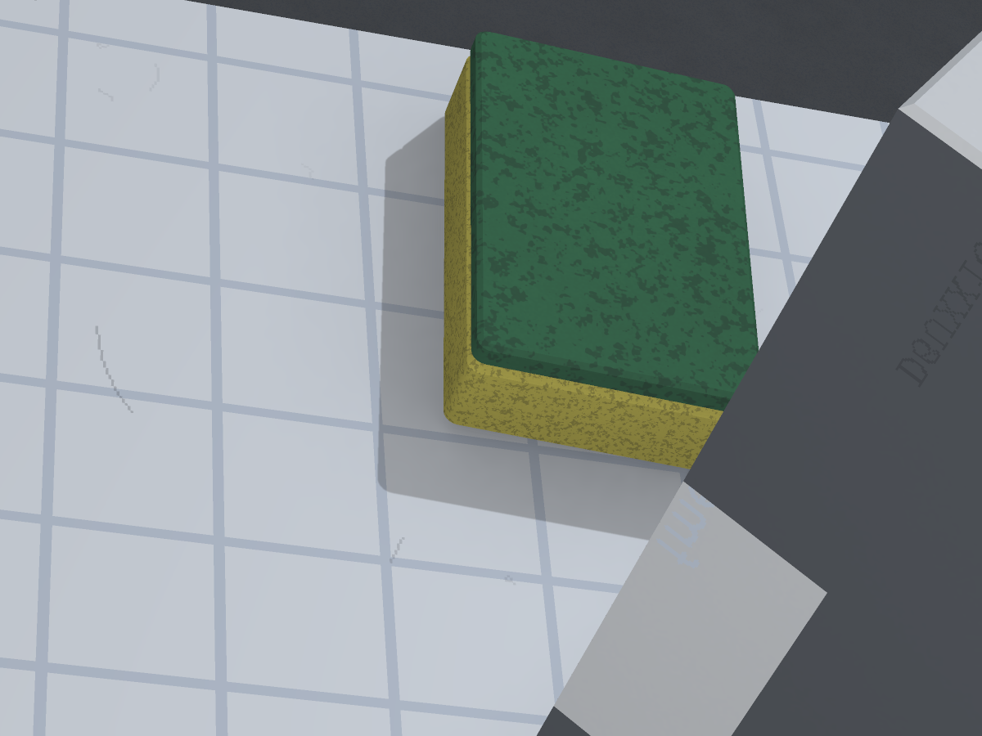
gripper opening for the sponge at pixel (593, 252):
63 millimetres
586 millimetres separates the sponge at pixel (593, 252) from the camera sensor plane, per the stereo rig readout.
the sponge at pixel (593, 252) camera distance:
586 millimetres
